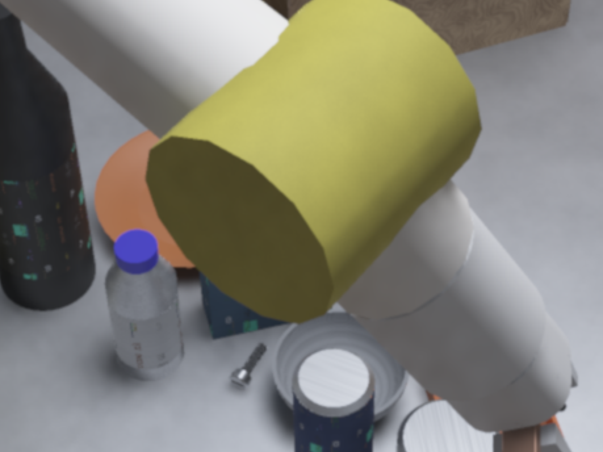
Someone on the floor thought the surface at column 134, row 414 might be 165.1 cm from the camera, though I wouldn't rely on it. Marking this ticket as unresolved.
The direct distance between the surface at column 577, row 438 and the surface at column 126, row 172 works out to 41.4 cm.
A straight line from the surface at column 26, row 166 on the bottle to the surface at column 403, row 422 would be 31.6 cm long.
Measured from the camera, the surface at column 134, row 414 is 127 cm away.
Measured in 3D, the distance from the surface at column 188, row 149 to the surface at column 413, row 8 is 82.2 cm.
